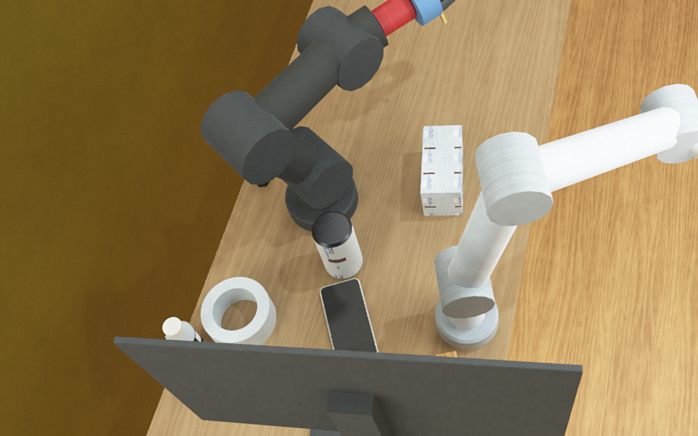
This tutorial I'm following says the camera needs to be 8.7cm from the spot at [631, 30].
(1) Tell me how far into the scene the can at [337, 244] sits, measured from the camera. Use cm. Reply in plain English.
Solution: Close to 122.8cm.
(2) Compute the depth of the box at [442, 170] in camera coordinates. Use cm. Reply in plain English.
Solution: Close to 131.6cm.
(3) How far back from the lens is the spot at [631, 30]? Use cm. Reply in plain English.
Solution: That's 266.3cm.
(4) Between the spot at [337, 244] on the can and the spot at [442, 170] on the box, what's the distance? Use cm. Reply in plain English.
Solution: Roughly 23.1cm in a straight line.
